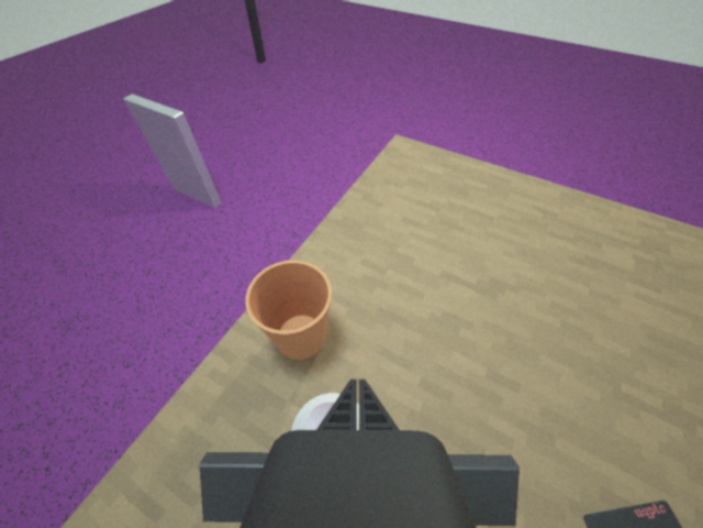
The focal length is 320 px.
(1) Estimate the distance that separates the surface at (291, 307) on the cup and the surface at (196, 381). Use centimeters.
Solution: 13.5 cm
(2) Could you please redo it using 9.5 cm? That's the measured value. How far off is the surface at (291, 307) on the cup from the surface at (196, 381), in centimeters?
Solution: It comes to 9.5 cm.
